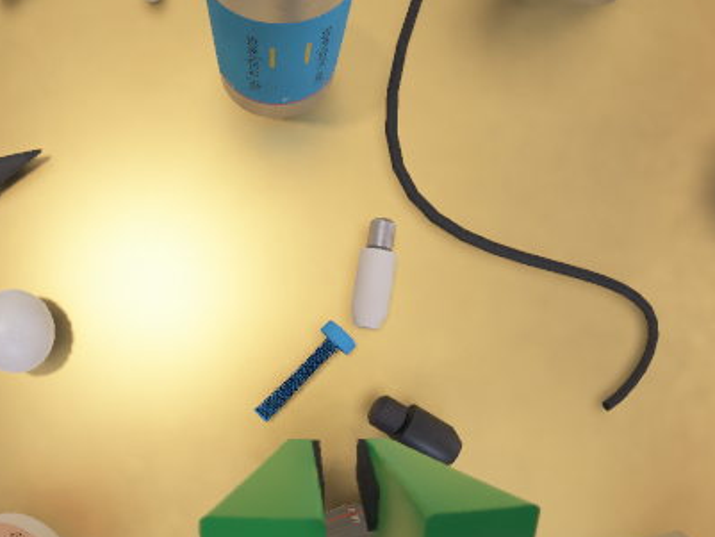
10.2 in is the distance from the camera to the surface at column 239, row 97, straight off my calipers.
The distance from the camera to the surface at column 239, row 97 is 10.2 in.
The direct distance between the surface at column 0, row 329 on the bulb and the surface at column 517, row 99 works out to 11.2 in.
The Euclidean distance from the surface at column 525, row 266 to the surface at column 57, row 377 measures 9.5 in.
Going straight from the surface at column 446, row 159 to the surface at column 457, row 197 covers 0.8 in.
